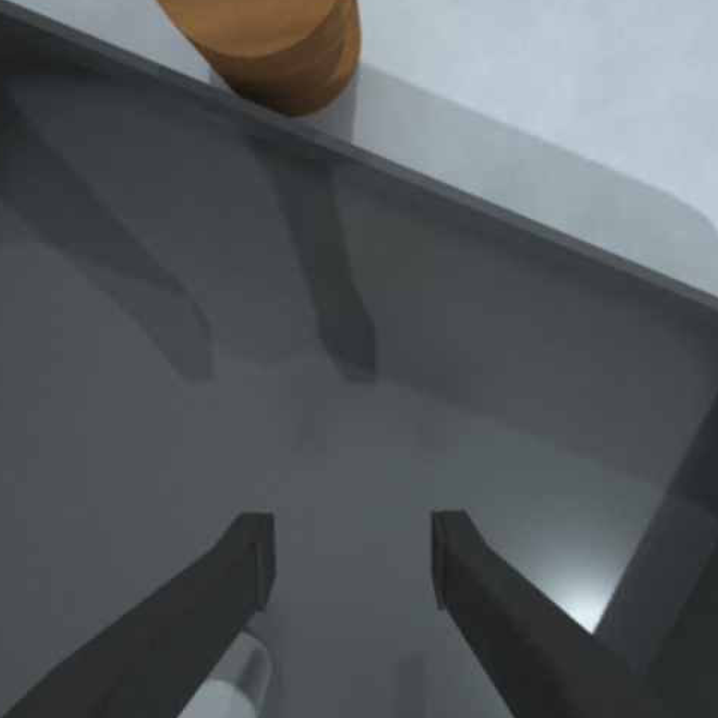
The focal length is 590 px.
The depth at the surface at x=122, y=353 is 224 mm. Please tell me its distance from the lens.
224 mm
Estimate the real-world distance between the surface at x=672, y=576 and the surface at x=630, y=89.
183 mm
